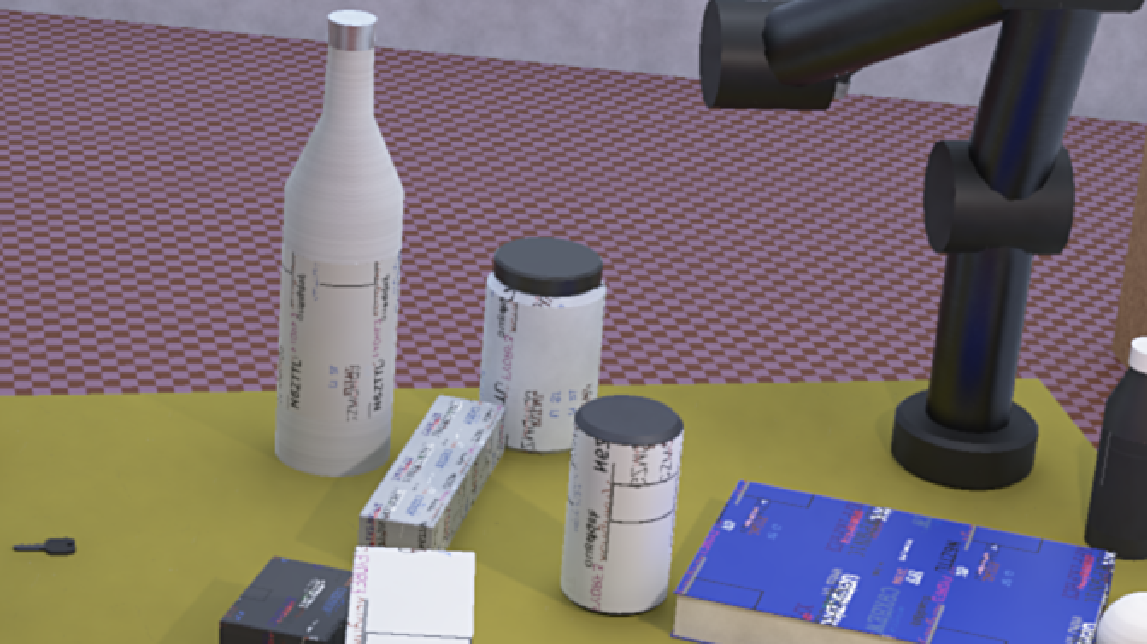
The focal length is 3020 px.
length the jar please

0.5 feet

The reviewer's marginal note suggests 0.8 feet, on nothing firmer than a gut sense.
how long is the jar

0.5 feet

